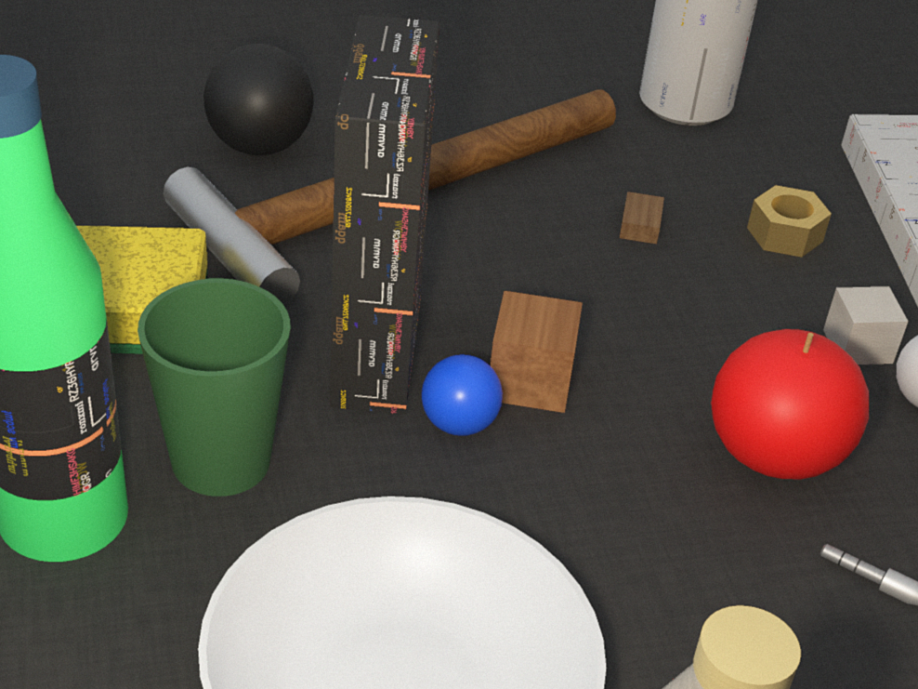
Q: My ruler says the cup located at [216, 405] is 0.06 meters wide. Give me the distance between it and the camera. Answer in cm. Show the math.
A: True size ≈ 6.0 cm, as given
Opposite edges: (155, 402), (284, 369)
Size in the image = √((284 - 155)² + (402 - 369)²) = 133 px
Focal length ≈ 1480 px
Depth = focal length · true size / size in the image = 1480 · 6.0 / 133 = 66.8 cm
